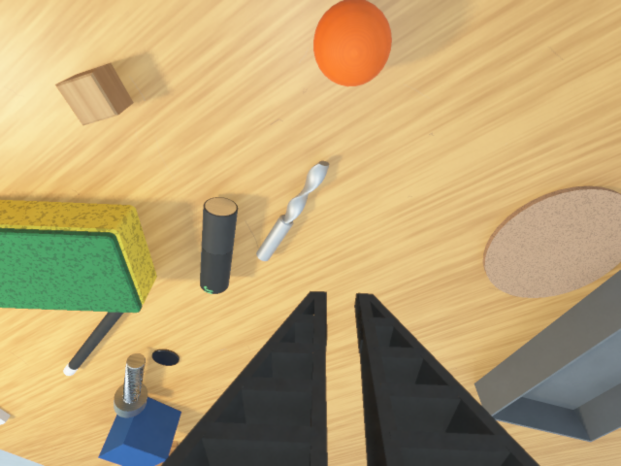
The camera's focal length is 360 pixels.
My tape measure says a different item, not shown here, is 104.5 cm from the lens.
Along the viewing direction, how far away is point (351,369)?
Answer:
I'd estimate 35 cm.
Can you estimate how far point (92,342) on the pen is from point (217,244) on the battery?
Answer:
Roughly 17.8 cm.
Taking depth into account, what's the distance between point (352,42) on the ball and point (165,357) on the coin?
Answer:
roughly 31.5 cm
